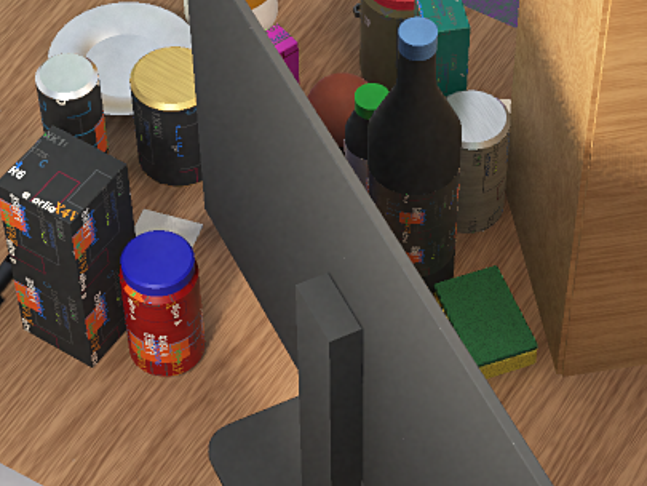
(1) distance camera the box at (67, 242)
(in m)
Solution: 1.78
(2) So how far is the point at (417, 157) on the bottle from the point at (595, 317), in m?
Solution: 0.2
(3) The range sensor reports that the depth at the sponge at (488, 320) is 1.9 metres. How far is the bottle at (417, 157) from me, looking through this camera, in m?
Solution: 1.79
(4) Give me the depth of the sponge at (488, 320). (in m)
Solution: 1.9
